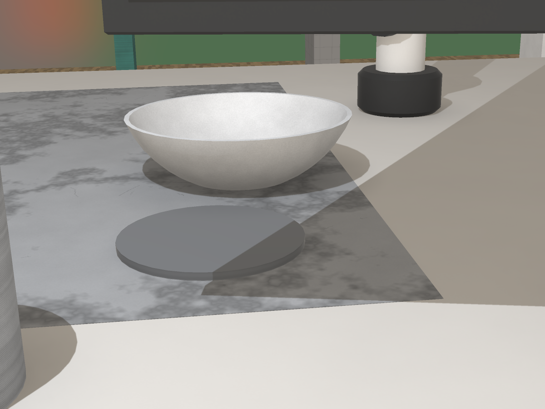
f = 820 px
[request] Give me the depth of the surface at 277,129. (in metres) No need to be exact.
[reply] Roughly 0.57 metres
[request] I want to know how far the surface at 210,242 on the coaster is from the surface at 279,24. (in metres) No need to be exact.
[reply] Roughly 0.16 metres
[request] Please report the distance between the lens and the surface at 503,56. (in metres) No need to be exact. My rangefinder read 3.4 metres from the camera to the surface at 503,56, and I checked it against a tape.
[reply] 3.4 metres
